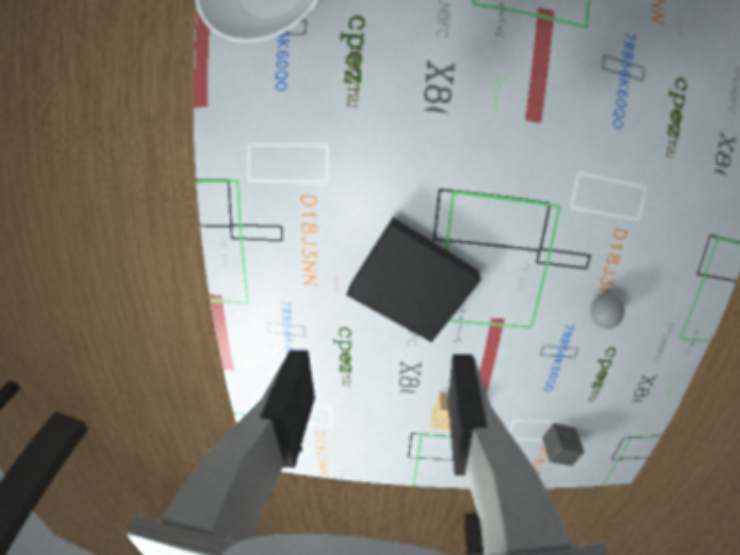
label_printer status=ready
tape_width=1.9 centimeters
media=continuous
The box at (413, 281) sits 39 centimeters from the camera.
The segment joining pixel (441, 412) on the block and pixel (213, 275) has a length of 30.9 centimeters.
